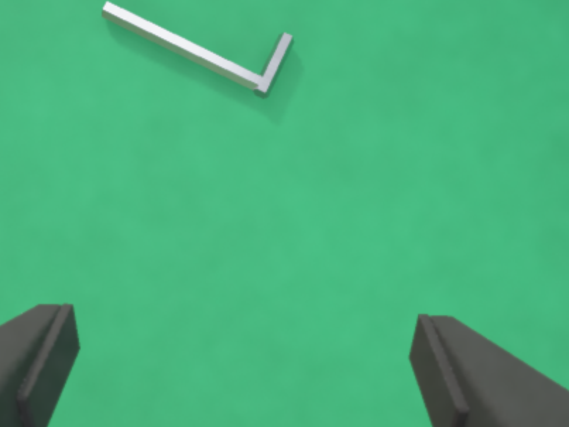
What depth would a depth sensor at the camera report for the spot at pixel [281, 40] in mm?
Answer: Approx. 211 millimetres.
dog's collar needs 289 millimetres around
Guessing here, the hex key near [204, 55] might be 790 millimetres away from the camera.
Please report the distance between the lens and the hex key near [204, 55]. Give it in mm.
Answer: Approx. 203 millimetres.
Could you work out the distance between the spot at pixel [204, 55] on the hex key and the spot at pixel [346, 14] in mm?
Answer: Approx. 67 millimetres.
